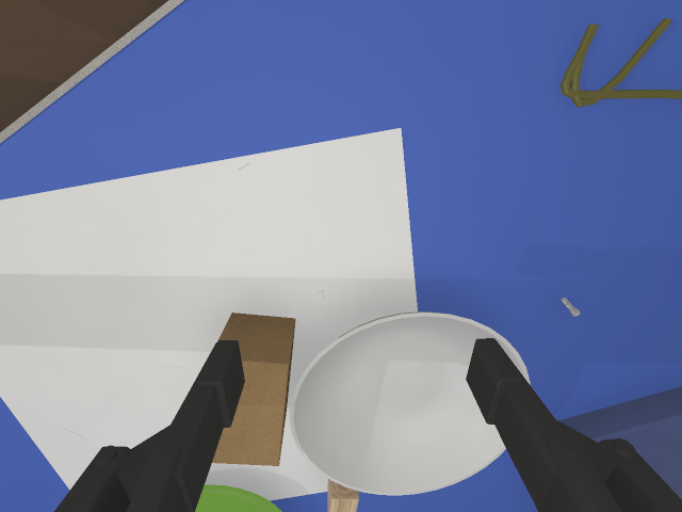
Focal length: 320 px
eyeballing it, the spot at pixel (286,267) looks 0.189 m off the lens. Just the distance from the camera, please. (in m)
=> Its depth is about 0.243 m.
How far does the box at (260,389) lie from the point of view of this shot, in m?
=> Roughly 0.215 m from the viewpoint.
